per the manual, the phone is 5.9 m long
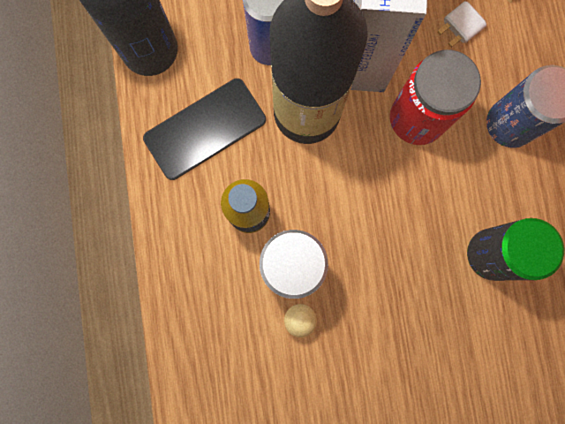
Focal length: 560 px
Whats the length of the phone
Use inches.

That 5.9 m doesn't fit this picture. I'd estimate 5.9 inches.

